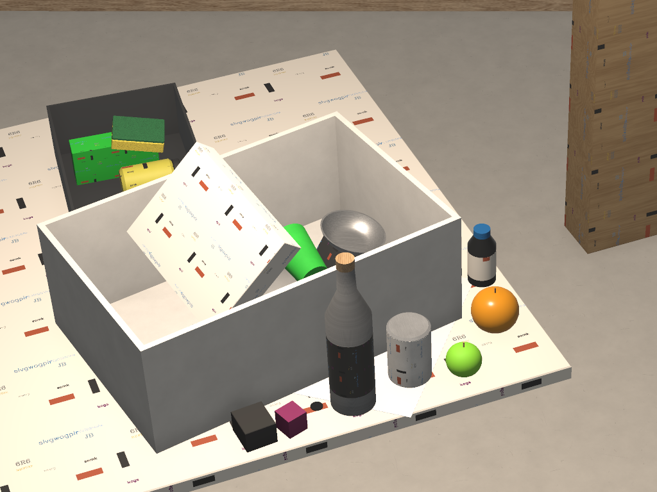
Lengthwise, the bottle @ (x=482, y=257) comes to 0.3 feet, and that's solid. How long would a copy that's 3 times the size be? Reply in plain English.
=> It works out to 0.9 feet.
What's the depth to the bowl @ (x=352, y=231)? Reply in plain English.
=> That's 7.6 feet.
